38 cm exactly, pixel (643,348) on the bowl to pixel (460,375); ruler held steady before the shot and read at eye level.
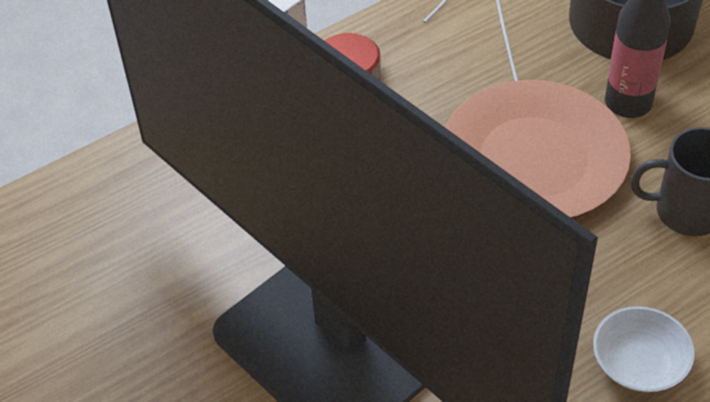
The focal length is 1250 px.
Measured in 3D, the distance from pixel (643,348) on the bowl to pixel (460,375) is 38 cm.
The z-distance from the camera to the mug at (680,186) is 176 cm.
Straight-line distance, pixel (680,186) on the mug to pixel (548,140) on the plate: 25 cm.
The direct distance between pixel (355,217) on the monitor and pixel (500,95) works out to 65 cm.
